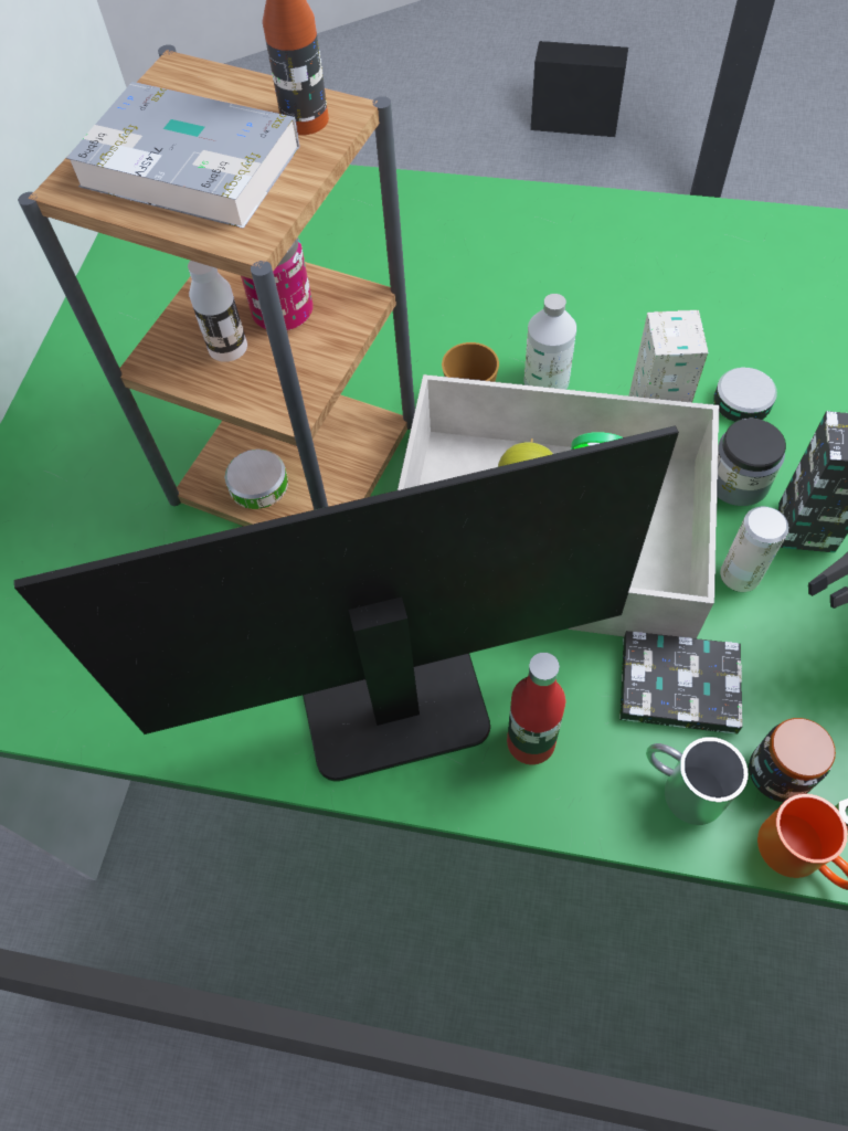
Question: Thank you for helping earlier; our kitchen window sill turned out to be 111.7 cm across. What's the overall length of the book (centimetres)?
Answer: 18.5

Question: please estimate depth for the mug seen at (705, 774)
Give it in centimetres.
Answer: 112.6

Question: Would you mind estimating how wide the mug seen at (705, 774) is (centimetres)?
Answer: 10.2

